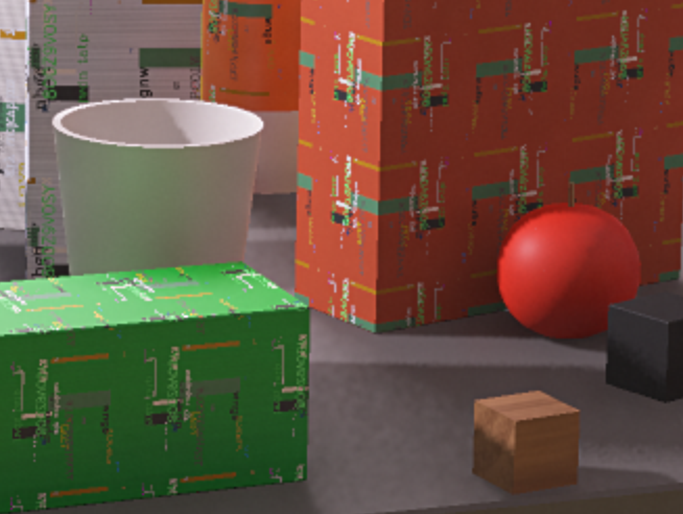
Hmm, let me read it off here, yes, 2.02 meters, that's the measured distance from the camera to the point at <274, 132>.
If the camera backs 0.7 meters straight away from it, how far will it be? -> 2.72 meters
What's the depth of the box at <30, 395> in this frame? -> 1.54 meters
